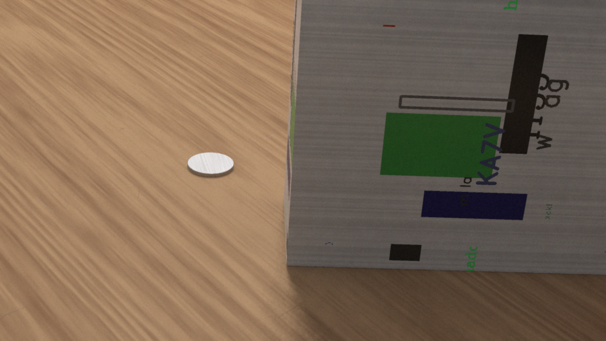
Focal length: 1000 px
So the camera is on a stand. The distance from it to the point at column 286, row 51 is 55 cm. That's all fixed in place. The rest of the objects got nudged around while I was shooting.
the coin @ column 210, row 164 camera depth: 42 cm.
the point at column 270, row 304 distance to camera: 34 cm.
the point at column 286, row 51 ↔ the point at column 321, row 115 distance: 22 cm.
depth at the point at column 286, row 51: 55 cm.
